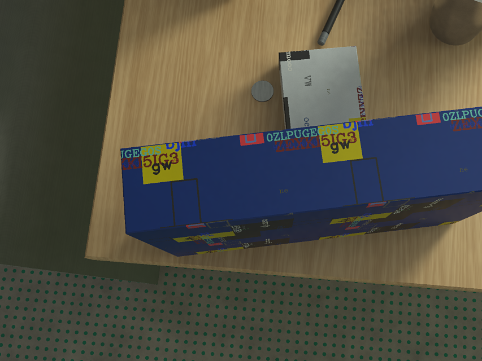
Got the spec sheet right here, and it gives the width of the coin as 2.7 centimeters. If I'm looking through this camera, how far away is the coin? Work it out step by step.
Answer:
Actual size = 2.7 cm (your figure)
Edge pixels: (251, 91), (273, 91)
Size in pixels = 273 - 251 = 22 px
Focal length ≈ 550 px
Depth = focal length · actual size / size in pixels = 550 · 2.7 / 22 = 67.5 cm
